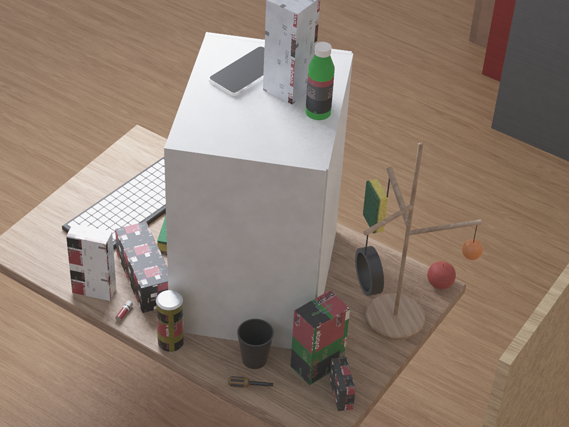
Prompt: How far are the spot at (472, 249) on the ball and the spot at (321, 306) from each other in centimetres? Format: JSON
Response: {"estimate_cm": 31}

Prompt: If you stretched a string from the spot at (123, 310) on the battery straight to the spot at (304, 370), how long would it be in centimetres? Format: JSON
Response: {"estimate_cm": 41}

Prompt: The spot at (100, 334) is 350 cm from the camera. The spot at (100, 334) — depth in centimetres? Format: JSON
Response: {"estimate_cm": 350}

